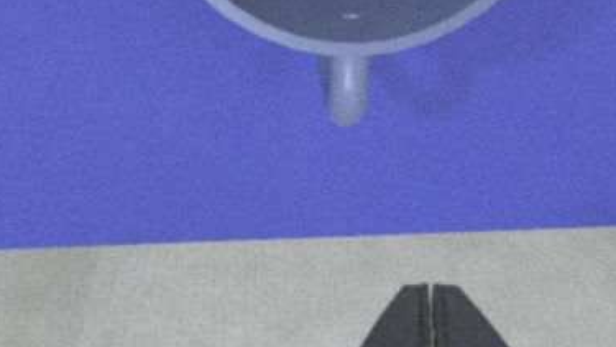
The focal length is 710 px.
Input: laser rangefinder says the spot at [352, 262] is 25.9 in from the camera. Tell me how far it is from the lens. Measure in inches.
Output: 25.9 in
